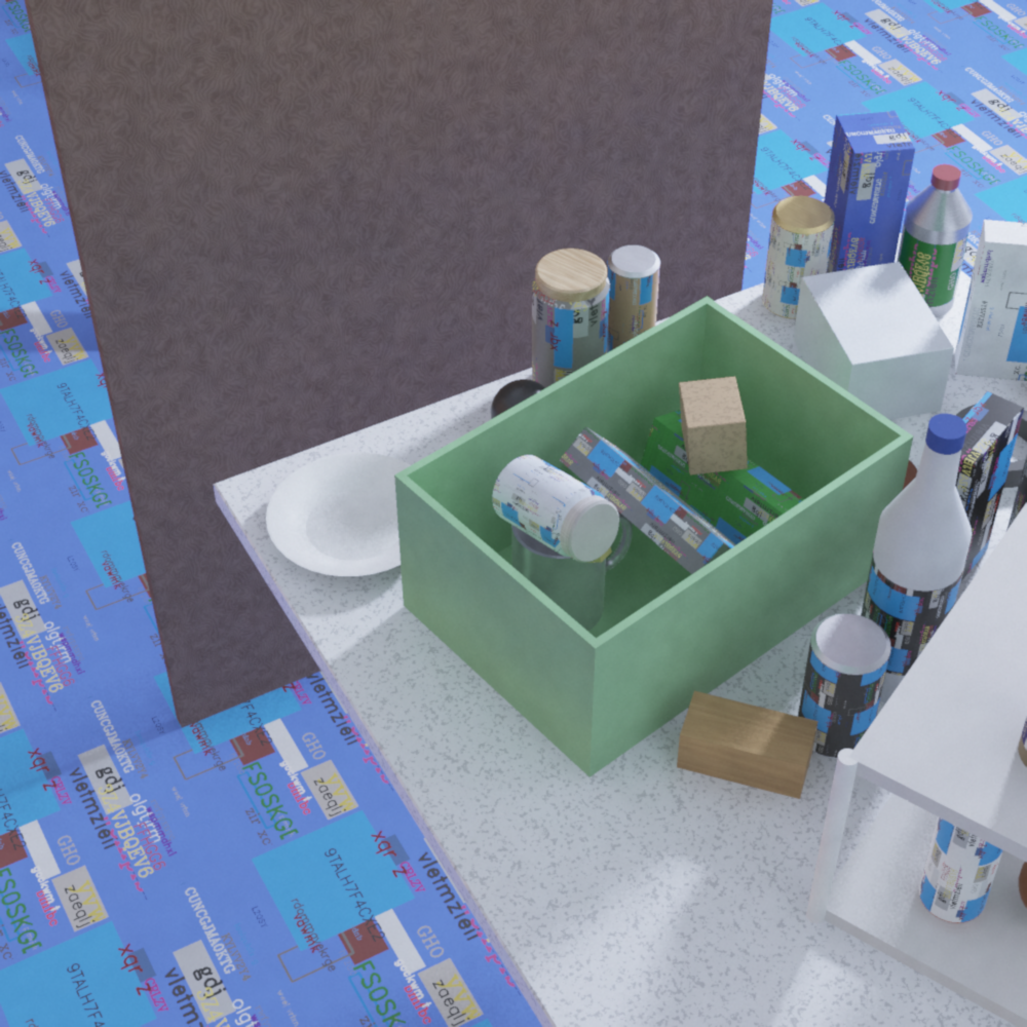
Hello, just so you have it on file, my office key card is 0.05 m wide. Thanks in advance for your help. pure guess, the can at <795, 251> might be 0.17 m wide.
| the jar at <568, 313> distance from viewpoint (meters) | 1.83 |
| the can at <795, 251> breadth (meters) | 0.07 |
